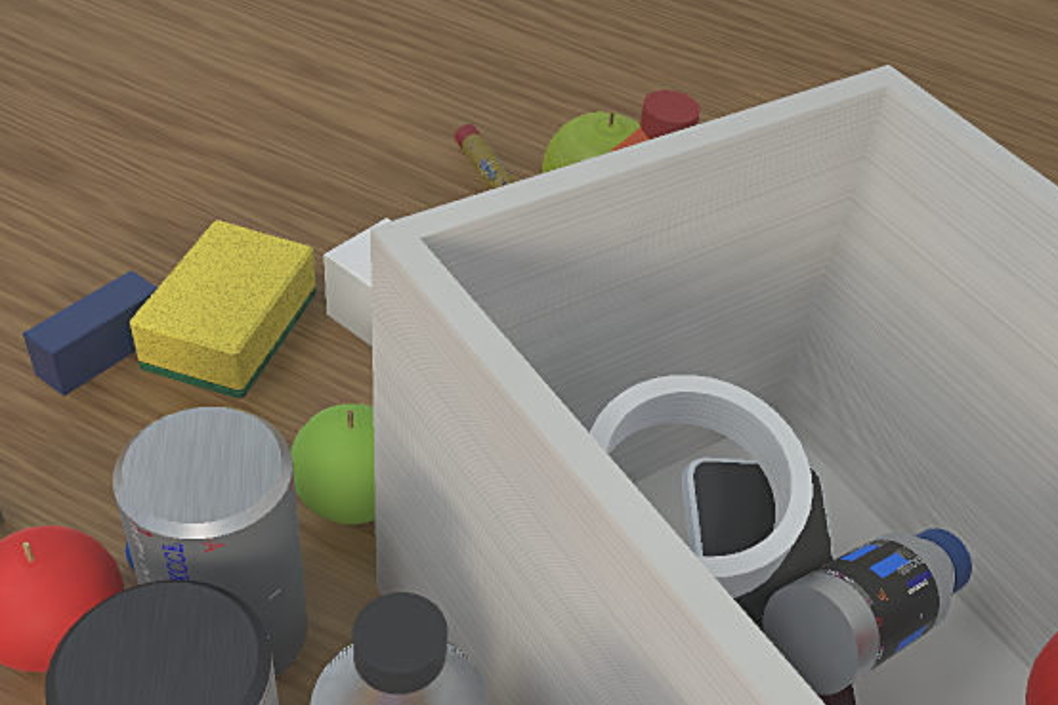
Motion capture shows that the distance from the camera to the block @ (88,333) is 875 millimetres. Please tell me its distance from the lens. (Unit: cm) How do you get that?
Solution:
Distance = 87.5 cm, as given
No estimate is needed, so the answer is 87.5 cm.
